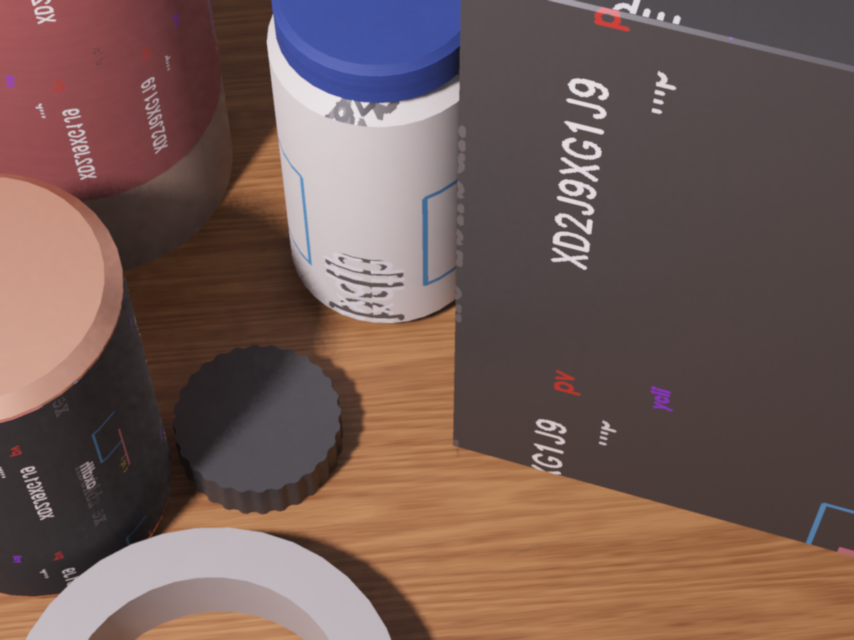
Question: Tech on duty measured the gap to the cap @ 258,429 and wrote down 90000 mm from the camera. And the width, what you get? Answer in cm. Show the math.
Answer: 90000 mm can't be right, so I'll go by the picture.
Distance from the camera ≈ 55.0 cm
Endpoints: (175, 442), (341, 416)
Span in the image = √((341 - 175)² + (442 - 416)²) = 168 px
Focal length ≈ 1890 px
Real span = distance from the camera × span in the image / focal length = 55.0 × 168 / 1890 = 4.9 cm
